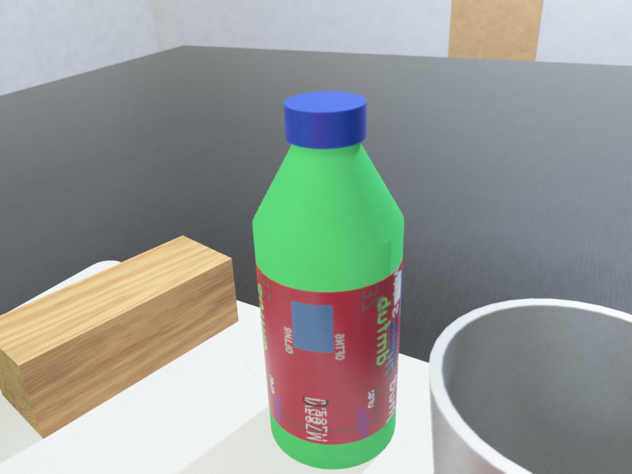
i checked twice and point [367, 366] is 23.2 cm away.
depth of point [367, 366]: 23.2 cm
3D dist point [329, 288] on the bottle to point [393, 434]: 9.9 cm
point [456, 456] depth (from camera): 12.7 cm
